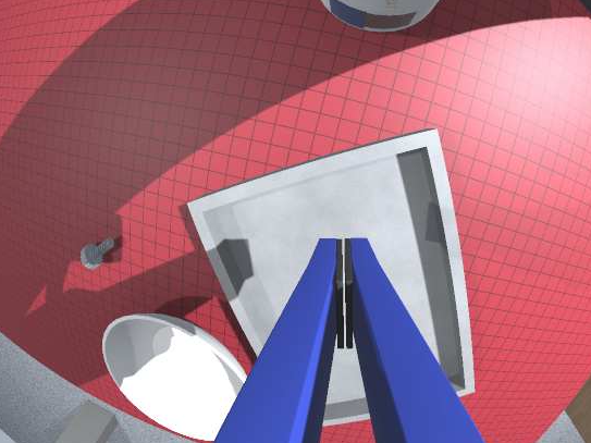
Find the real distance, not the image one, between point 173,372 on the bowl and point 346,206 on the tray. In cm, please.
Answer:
Roughly 21.5 cm.
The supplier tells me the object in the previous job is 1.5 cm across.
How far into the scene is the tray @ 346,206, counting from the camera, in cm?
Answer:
The camera is 18.5 cm from the tray @ 346,206.
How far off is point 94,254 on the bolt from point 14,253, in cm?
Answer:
The distance is about 16.6 cm.
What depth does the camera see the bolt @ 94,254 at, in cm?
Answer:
About 21.6 cm from the camera.
